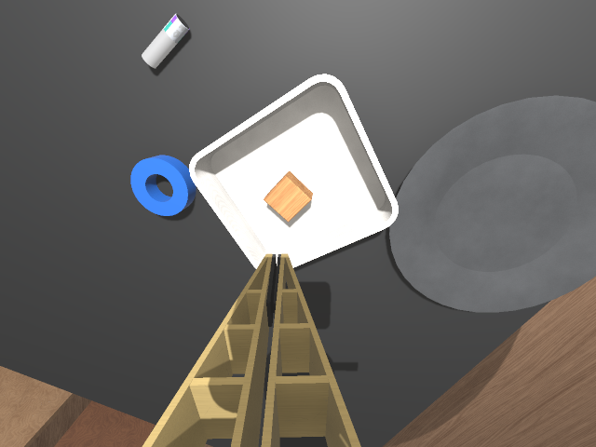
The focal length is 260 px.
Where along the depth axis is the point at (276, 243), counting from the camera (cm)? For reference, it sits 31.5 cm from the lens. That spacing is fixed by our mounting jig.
The stated value is 31.5 cm.
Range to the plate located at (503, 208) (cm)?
The camera is 26.5 cm from the plate located at (503, 208).
